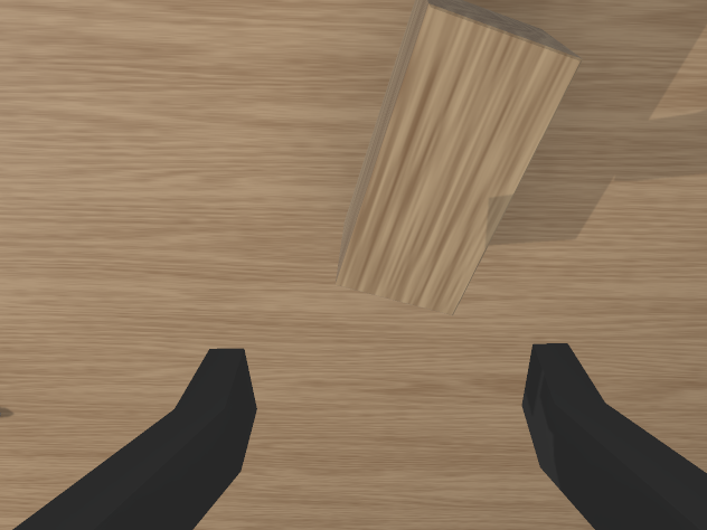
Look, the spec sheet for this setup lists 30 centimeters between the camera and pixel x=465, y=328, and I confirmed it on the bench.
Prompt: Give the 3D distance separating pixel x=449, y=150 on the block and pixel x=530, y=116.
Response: around 2.9 centimeters

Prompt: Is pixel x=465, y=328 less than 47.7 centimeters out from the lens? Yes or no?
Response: yes

